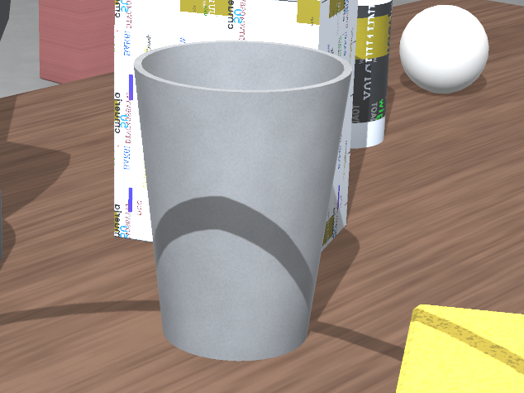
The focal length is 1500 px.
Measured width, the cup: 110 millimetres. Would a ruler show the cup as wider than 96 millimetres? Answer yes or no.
Yes.
